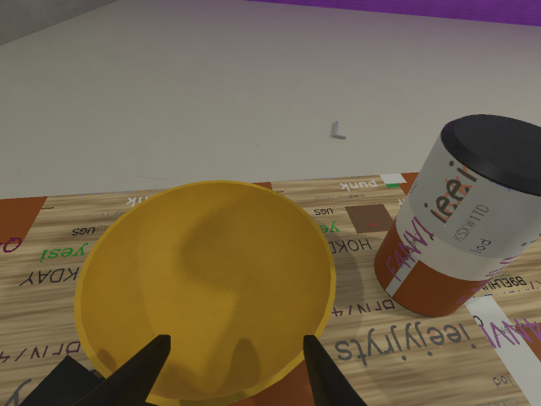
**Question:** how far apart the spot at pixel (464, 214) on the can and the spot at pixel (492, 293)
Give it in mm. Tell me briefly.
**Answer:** Looks like 124 millimeters.

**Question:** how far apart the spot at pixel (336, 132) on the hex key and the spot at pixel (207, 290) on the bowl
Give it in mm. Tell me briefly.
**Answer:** Estimated: 257 millimeters.

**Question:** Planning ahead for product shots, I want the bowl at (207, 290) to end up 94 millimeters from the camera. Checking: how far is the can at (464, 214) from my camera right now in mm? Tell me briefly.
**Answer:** Somewhere near 139 millimeters.

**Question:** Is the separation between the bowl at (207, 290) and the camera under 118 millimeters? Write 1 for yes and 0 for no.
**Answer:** 0

